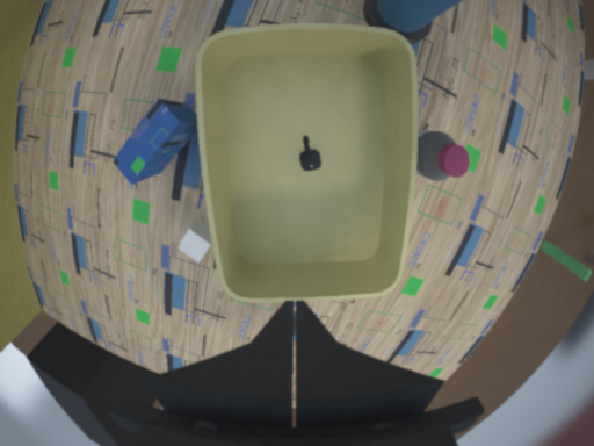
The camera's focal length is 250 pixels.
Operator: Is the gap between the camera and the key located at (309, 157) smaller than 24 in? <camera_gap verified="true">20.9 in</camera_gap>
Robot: yes
